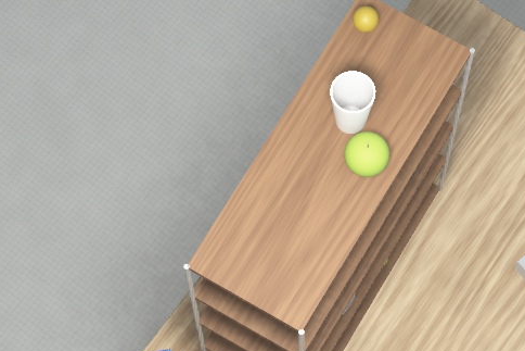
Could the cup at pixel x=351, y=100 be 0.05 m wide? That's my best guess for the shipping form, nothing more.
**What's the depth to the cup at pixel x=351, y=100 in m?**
2.65 m

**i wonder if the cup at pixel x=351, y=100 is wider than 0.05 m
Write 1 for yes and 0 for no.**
1

